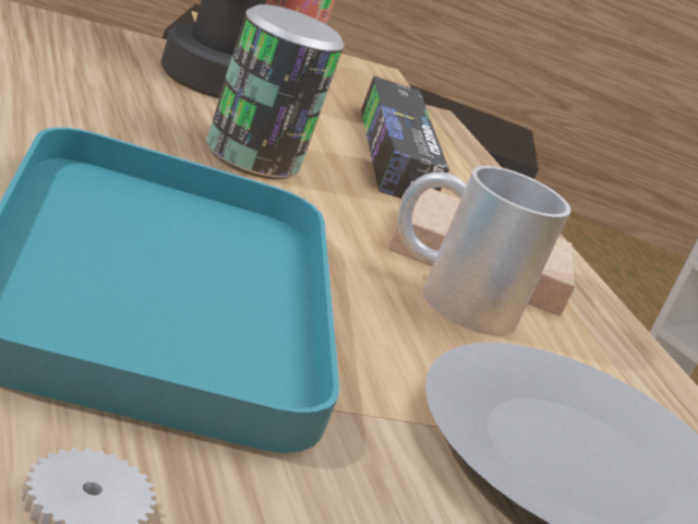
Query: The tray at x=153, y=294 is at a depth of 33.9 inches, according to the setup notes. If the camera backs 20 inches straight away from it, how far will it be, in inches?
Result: 53.9 inches
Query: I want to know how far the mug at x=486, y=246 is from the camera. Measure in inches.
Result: approx. 38.2 inches
